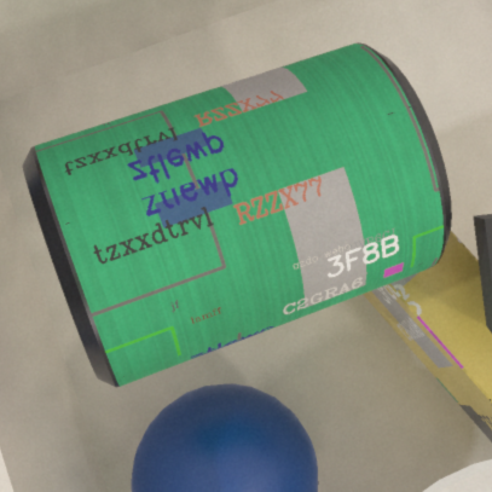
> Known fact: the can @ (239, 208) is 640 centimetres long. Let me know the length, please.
About 10.8 centimetres, going by the photo. Is 640 centimetres a typo?
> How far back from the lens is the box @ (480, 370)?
~31.4 centimetres.
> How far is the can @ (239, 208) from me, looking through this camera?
~24.9 centimetres.
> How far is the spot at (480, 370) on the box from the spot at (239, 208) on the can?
~11.4 centimetres.
